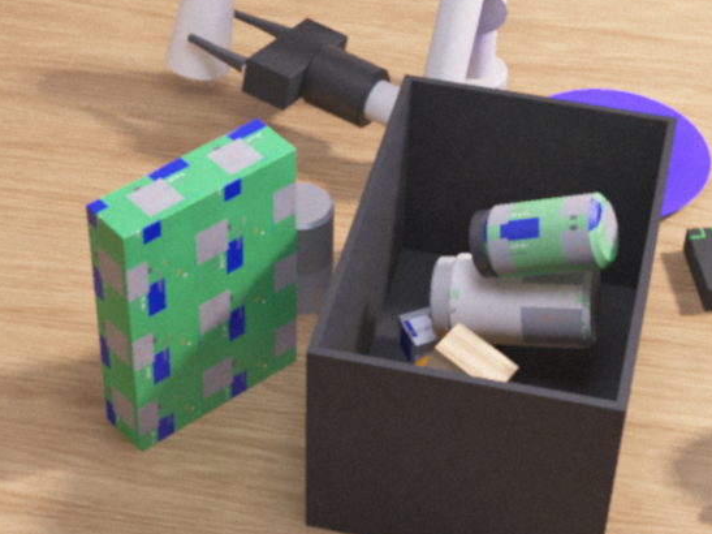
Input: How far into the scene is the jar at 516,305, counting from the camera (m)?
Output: 1.75
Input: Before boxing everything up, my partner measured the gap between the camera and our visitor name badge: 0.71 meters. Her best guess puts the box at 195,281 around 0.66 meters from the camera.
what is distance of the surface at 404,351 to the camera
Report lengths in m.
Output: 1.86
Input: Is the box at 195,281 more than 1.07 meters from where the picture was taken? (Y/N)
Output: Y
